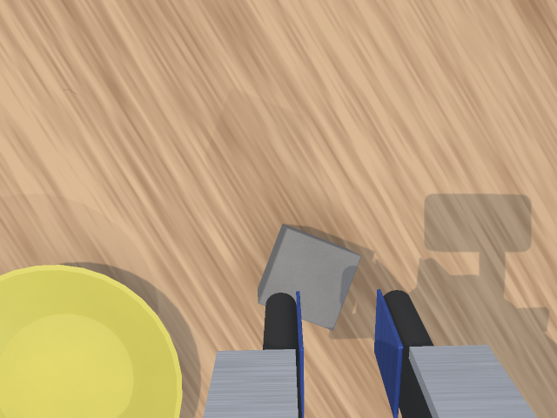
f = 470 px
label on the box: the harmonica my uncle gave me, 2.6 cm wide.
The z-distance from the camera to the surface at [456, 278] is 30.7 cm.
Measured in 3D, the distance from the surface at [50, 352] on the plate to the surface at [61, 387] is 2.3 cm.
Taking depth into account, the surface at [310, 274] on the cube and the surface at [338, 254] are 1.9 cm apart.
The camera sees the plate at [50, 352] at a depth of 29 cm.
